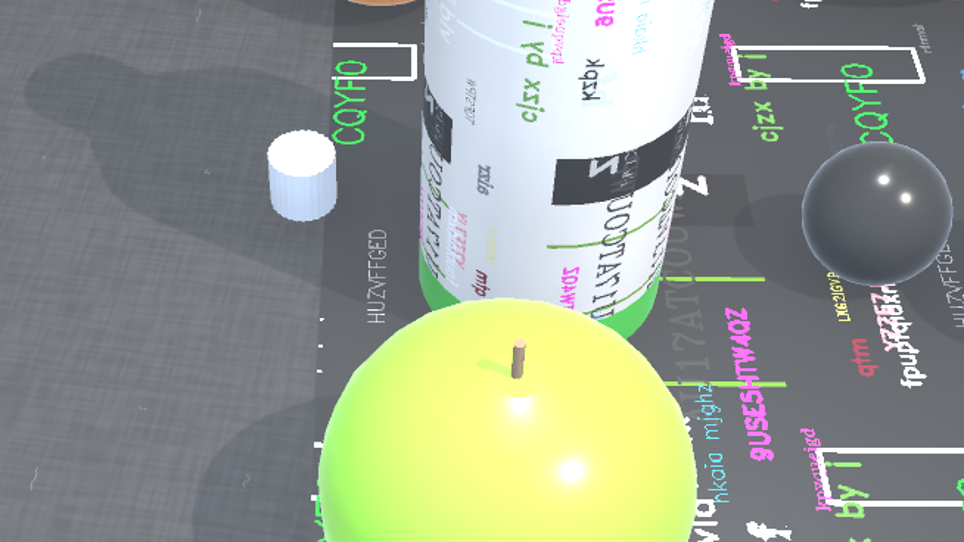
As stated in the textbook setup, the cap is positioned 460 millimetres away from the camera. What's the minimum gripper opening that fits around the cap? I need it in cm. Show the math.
Depth: about 46.0 cm, as given
Endpoints: (270, 178), (335, 173)
Apparent size = sqrt((335 - 270)^2 + (178 - 173)^2) = 65 px
Focal length: about 1580 px
True size = depth * apparent size / focal length = 46.0 * 65 / 1580 = 1.9 cm
